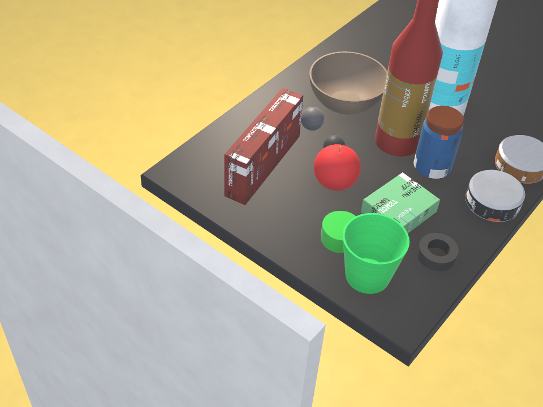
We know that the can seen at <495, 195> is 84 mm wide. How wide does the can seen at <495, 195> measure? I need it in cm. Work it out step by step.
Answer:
True span = 8.4 cm (your figure)
Answer: 8.4 cm
